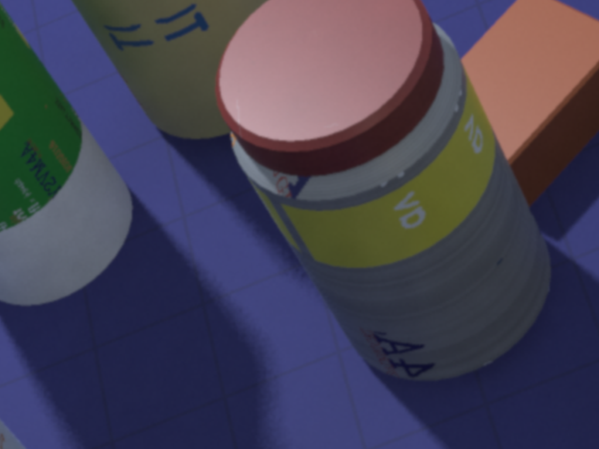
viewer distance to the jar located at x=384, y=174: 58 centimeters
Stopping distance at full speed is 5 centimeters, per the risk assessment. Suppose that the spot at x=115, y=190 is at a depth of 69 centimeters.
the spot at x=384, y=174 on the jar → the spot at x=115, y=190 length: 16 centimeters
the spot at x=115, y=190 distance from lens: 69 centimeters
